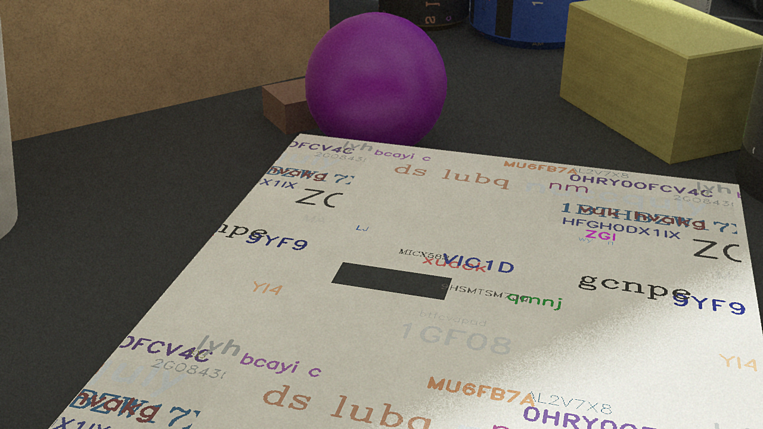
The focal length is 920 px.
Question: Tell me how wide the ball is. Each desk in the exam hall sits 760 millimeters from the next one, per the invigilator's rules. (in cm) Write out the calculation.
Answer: Depth ~ 35.5 cm
Endpoints: (306, 69), (446, 85)
Apparent size = sqrt((446 - 306)**2 + (85 - 69)**2) = 141 px
True size = depth * apparent size / focal length = 35.5 * 141 / 920 = 5.4 cm
